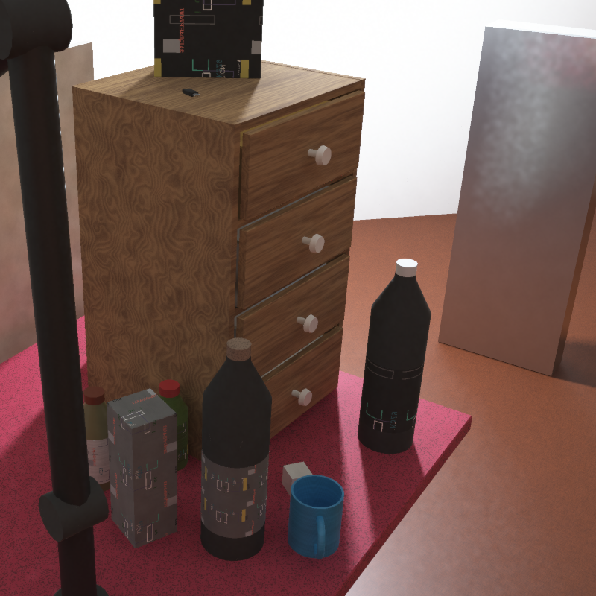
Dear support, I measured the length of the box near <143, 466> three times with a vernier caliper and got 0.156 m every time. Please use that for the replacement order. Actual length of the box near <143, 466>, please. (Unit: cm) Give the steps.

True size = 15.6 cm (given)
There's nothing to calculate: the length is 15.6 cm.
